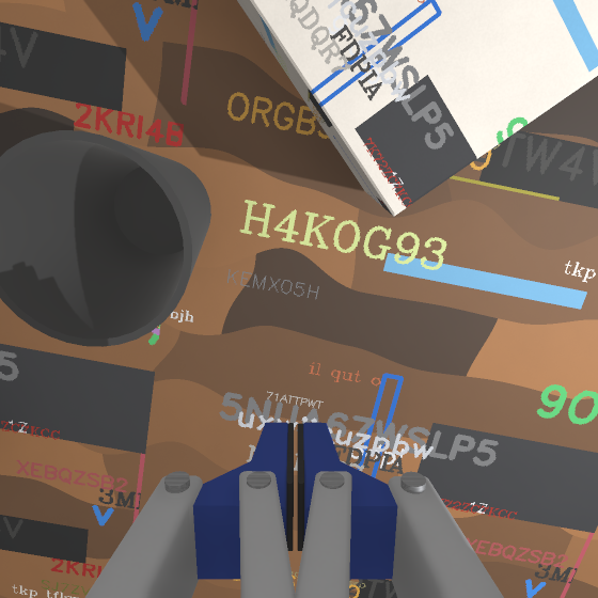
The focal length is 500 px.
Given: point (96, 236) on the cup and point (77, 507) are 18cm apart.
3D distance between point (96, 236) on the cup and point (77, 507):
18cm
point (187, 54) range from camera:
22.6cm
